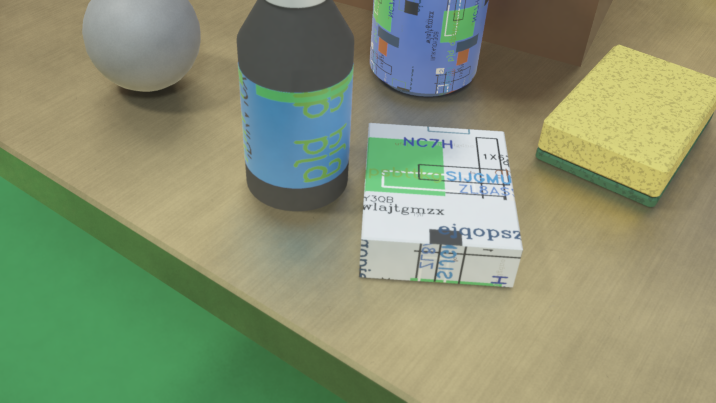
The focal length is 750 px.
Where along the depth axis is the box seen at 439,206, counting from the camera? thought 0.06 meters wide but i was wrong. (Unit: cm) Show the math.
Actual size: about 6.9 cm
Edges: (363, 200), (516, 209)
Apparent size = sqrt((516 - 363)^2 + (209 - 200)^2) = 153 px
Distance from the camera = focal length * actual size / apparent size = 750 * 6.9 / 153 = 33.8 cm
